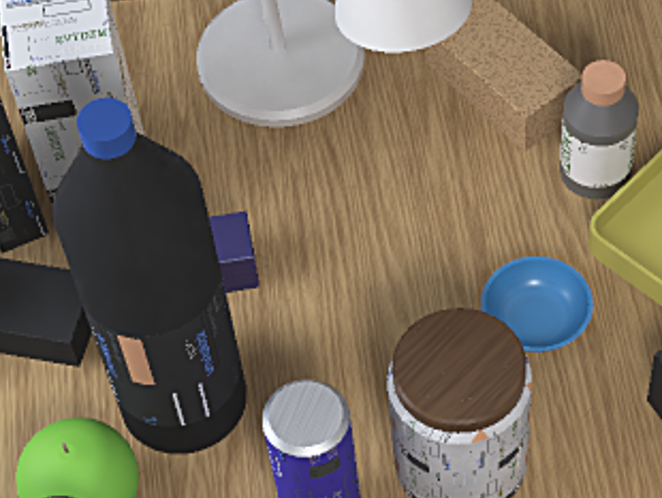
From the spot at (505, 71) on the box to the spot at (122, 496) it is 429 mm.
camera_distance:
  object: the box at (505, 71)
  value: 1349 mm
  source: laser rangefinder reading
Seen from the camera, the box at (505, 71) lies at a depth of 1349 mm.
